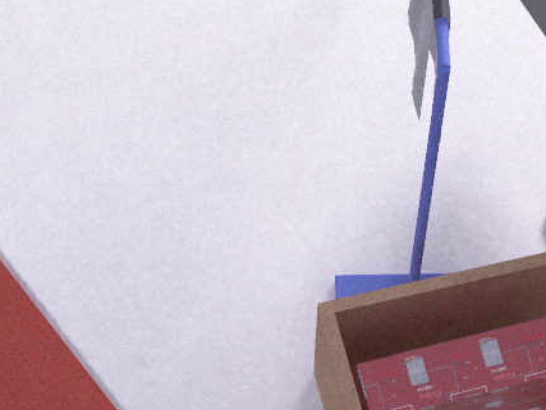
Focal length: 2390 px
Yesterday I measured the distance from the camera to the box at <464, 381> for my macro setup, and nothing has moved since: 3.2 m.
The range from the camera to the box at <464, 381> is 3.2 m.
